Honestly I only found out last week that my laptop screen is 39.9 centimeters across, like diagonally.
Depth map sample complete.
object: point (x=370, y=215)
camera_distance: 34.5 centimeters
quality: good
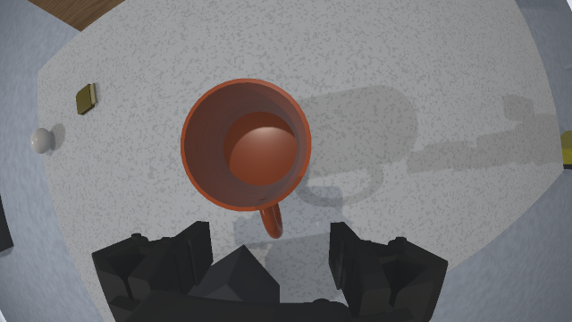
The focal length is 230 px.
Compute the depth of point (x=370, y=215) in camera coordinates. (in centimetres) 34.5
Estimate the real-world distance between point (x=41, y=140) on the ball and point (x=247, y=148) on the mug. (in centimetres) 45.3
